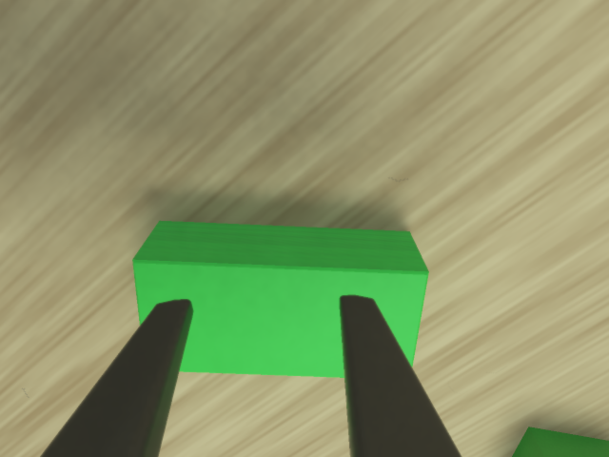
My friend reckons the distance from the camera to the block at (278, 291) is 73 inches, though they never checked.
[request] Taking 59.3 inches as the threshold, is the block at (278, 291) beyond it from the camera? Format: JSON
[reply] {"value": false}
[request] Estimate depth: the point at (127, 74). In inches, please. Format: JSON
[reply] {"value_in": 4.6}
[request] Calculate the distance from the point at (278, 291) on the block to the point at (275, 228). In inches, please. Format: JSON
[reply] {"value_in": 0.9}
